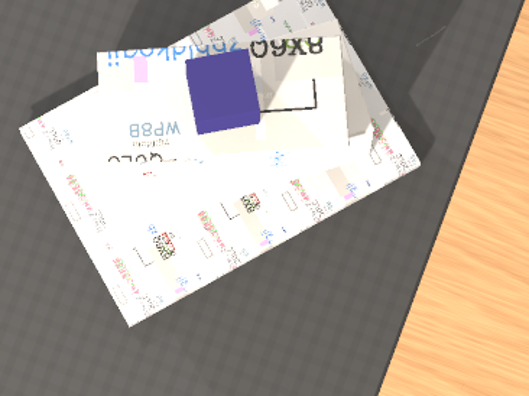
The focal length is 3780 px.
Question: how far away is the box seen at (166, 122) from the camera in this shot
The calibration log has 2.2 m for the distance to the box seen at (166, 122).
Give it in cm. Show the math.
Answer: Distance from the camera = 220.0 cm (from the question)
No estimate is needed, so the answer is 220.0 cm.
